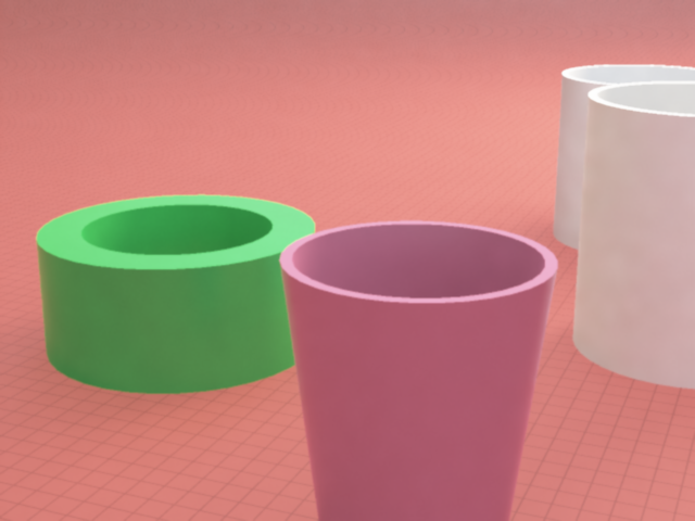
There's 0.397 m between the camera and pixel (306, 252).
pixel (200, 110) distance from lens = 1.384 m
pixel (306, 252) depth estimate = 0.397 m
